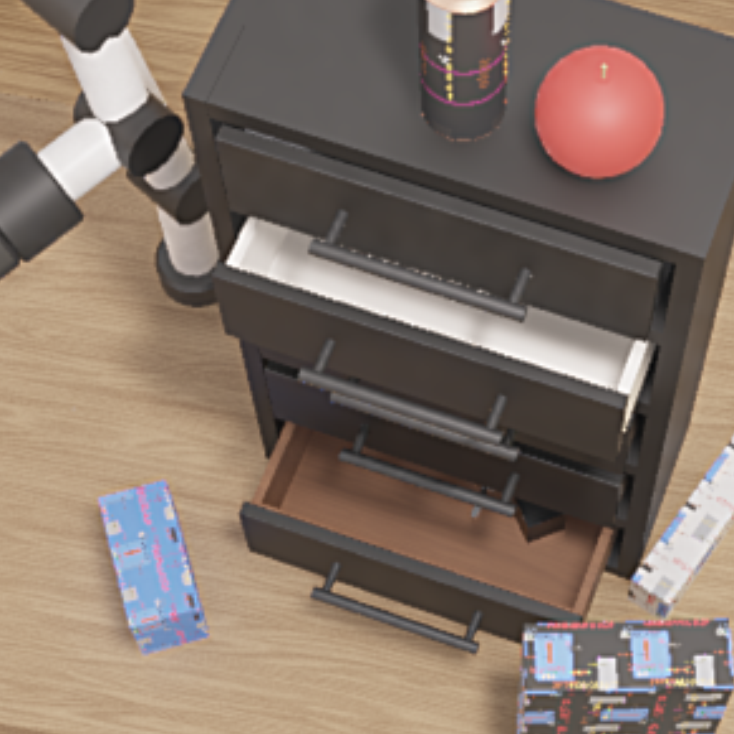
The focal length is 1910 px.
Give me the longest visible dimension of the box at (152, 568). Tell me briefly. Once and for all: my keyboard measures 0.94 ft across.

The longest visible dimension of the box at (152, 568) is 0.4 ft.

